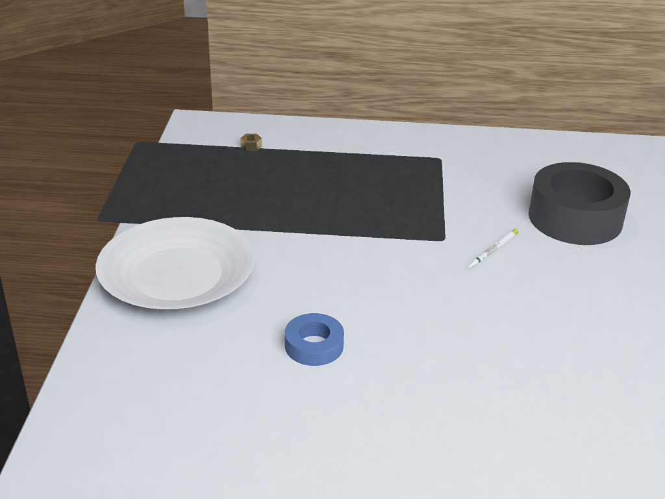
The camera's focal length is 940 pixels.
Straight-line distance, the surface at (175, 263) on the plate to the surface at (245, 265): 3.4 inches.
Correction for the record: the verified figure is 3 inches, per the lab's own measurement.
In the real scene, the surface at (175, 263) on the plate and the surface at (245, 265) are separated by 3 inches, point to point.
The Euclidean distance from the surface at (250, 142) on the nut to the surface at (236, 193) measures 3.9 inches.
